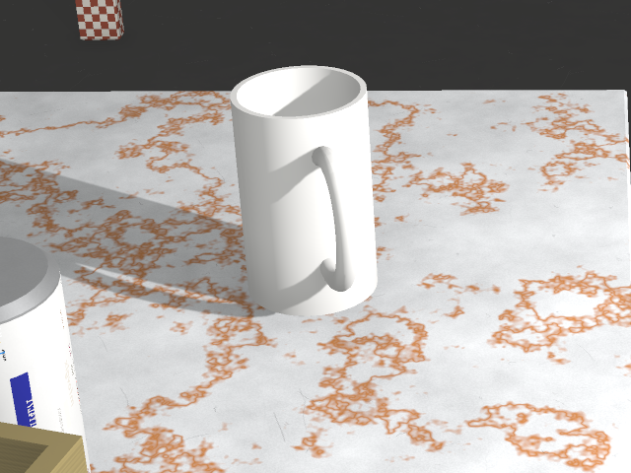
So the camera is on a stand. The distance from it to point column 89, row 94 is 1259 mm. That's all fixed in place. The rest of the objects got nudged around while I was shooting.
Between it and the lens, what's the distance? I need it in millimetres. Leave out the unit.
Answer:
1259
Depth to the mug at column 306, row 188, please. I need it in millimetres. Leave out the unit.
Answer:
915
